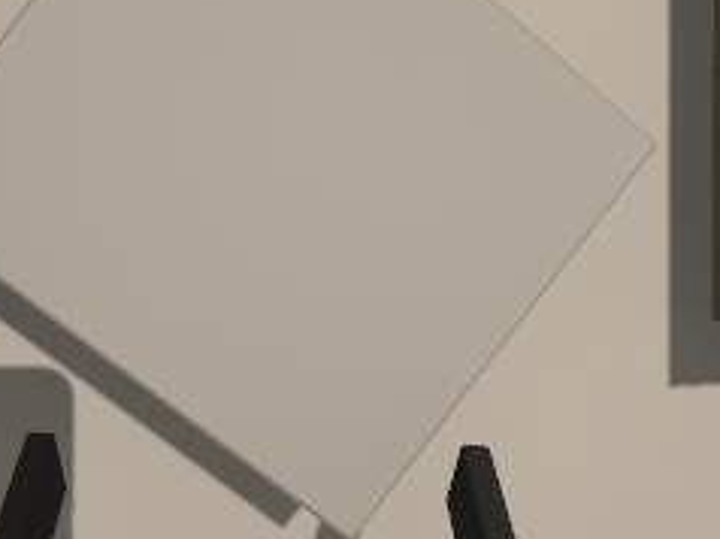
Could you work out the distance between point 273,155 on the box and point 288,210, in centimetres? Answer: around 0.9 cm
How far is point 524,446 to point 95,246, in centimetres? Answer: around 10.3 cm
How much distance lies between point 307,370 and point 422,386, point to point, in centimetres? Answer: around 2 cm
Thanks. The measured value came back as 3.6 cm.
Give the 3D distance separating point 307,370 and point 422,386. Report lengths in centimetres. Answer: 3.6 cm
